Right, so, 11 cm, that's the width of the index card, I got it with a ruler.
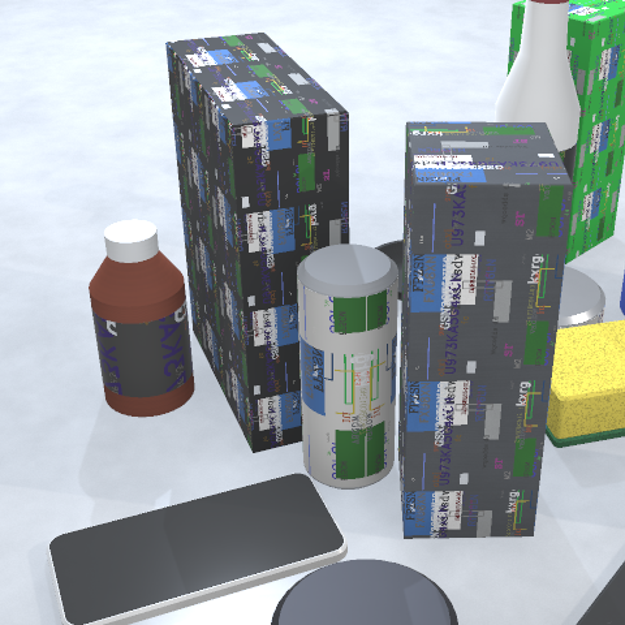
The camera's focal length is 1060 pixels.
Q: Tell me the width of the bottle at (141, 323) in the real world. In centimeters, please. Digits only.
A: 5.4
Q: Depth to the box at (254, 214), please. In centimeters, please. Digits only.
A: 55.3
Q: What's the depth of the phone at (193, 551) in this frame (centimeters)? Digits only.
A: 54.9
